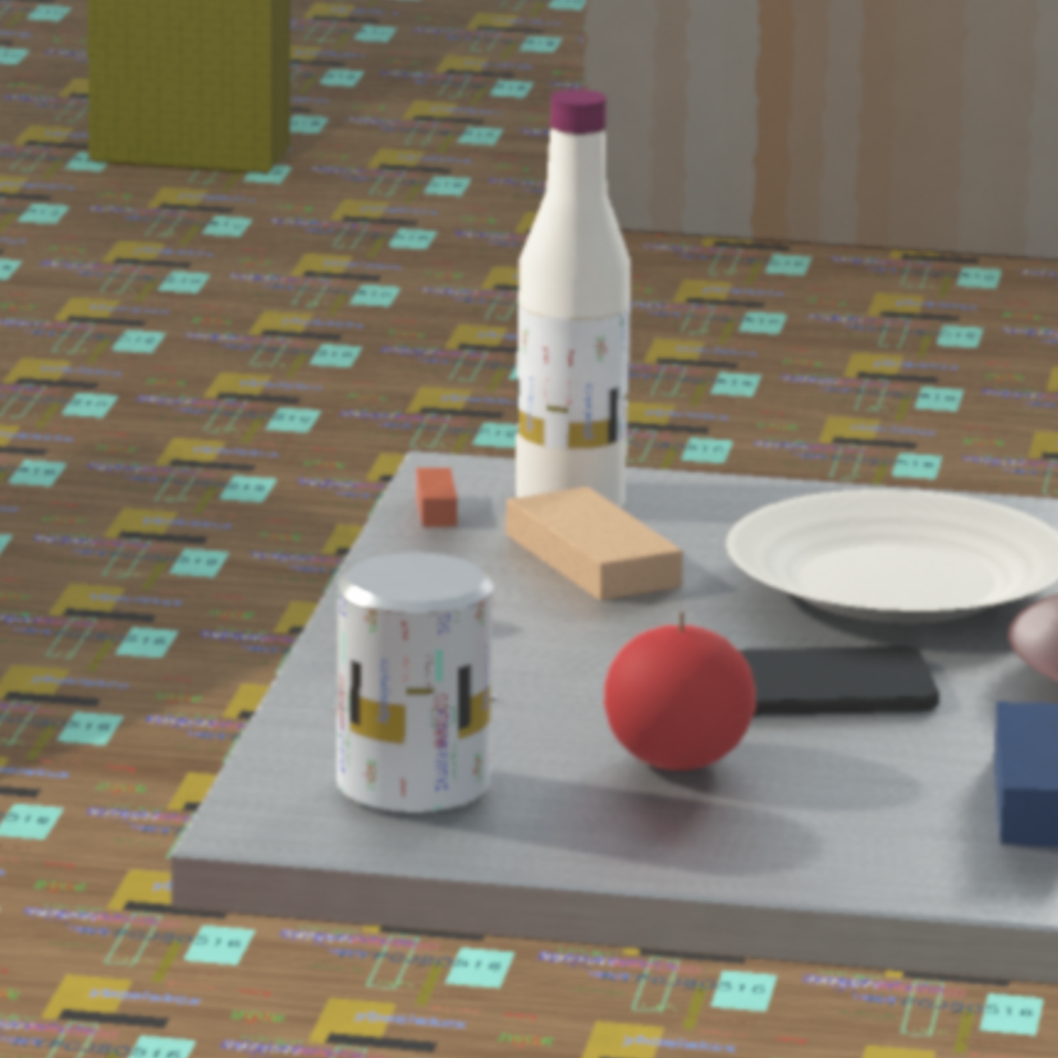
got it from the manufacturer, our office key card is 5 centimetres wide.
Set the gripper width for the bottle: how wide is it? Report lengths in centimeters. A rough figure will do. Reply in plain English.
The width of the bottle is 6 centimetres.
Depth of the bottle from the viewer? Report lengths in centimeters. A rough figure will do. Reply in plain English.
The bottle is at a depth of 305 centimetres.
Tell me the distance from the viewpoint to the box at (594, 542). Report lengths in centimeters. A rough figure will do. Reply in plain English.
The camera sees the box at (594, 542) at a depth of 299 centimetres.
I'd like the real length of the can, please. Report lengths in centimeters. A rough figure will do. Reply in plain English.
The true length of the can, not its pixel size, is 12 centimetres.
